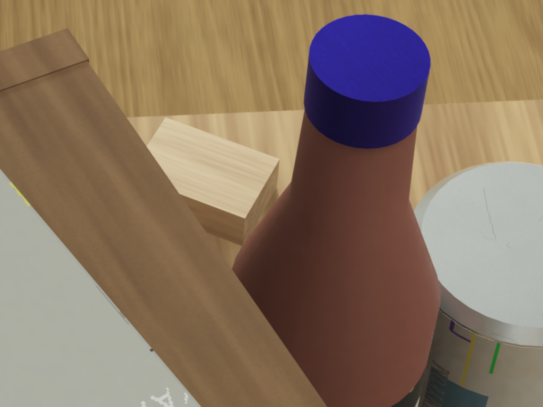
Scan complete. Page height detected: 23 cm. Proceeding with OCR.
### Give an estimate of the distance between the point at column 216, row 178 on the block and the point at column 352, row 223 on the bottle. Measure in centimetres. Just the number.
23.4

